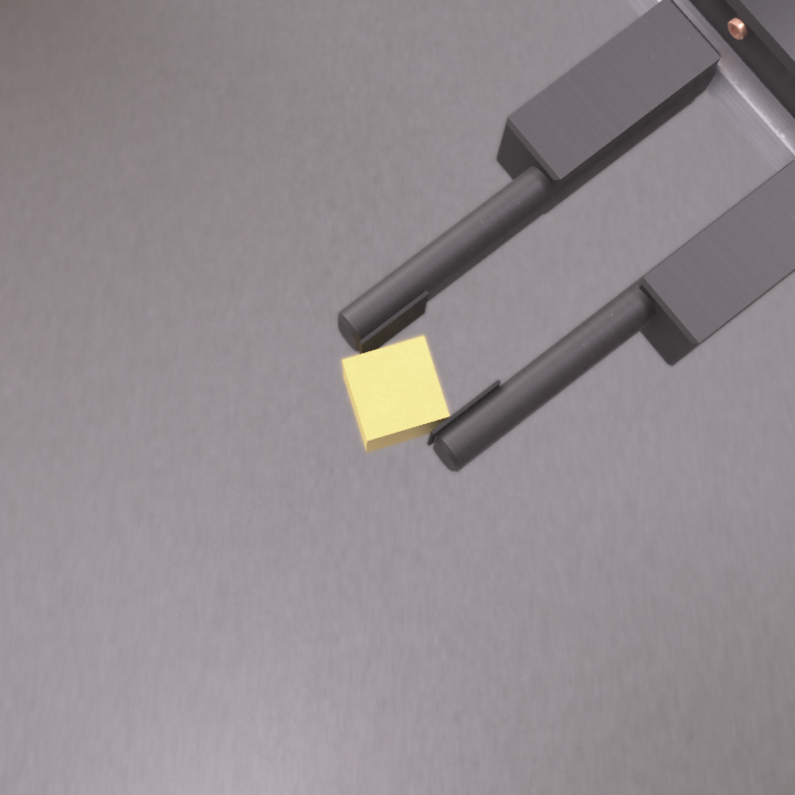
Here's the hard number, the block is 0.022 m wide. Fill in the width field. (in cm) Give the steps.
True span ≈ 2.2 cm (as stated)
So the width is 2.2 cm.
